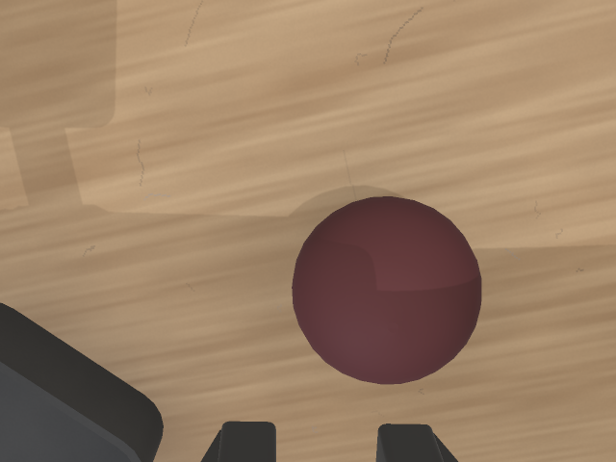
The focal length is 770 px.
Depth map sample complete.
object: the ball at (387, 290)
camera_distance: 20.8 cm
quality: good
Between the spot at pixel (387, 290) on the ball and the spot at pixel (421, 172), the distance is 6 cm.
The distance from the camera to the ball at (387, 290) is 20.8 cm.
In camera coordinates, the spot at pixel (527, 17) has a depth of 24 cm.
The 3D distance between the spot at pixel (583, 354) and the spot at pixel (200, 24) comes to 17.1 cm.
